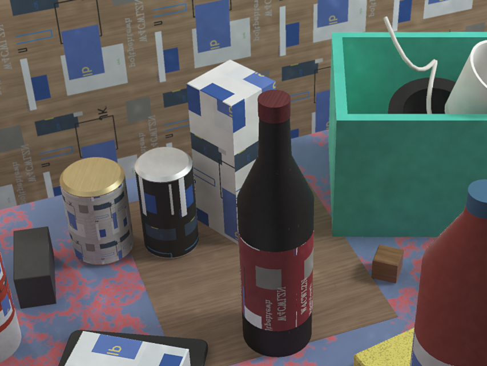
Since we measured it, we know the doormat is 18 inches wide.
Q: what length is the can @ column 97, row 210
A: 5 inches
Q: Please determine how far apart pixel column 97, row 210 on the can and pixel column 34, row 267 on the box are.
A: 3.7 inches
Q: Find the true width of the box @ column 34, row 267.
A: 1.8 inches
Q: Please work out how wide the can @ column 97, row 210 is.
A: 2.8 inches
